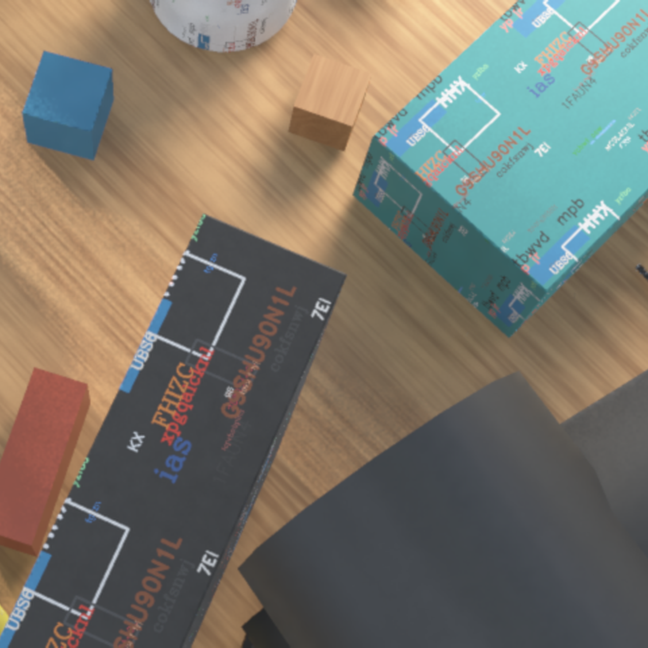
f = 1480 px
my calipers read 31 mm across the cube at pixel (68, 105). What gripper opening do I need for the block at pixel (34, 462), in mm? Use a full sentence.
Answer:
The true width of the block at pixel (34, 462) is 23 mm.
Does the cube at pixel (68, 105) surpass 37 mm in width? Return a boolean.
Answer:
False
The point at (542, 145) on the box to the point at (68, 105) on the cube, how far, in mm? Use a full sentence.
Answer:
The segment joining the point at (542, 145) on the box and the point at (68, 105) on the cube has a length of 176 mm.
